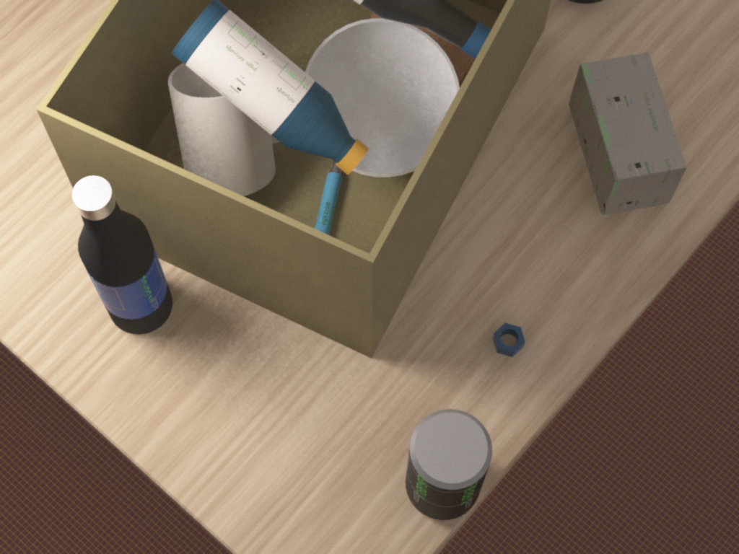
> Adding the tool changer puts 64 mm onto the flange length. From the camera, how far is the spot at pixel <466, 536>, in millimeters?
It's 1963 mm away.
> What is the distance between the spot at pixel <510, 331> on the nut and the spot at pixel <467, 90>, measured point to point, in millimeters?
Around 251 mm.
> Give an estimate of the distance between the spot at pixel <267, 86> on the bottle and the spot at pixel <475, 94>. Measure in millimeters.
Roughly 176 mm.
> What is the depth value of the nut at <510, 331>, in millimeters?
It's about 1177 mm away.
